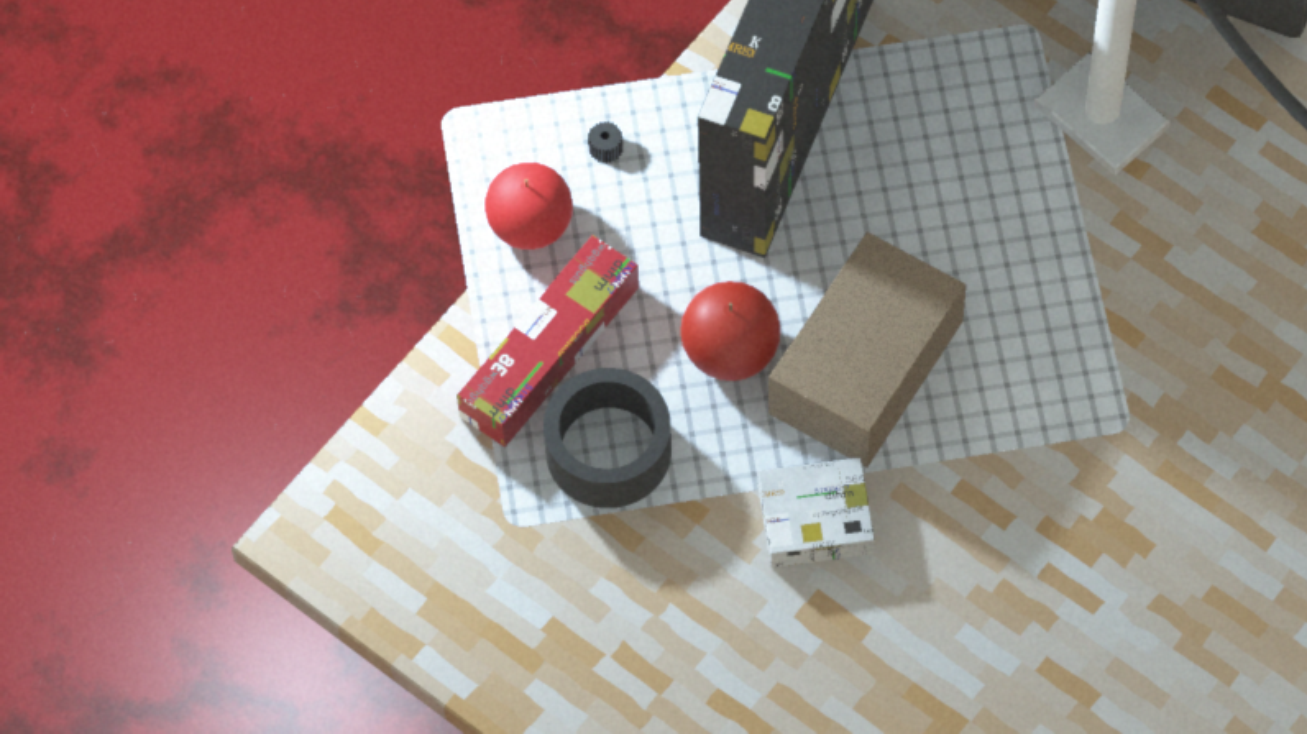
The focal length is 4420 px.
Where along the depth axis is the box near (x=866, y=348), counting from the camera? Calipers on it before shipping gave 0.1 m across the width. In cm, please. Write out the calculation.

Real span: about 10.0 cm (as stated)
Edge pixels: (811, 312), (919, 383)
Span in pixels = sqrt((919 - 811)^2 + (383 - 312)^2) = 129 px
Depth = focal length * real span / span in pixels = 4420 * 10.0 / 129 = 342.6 cm
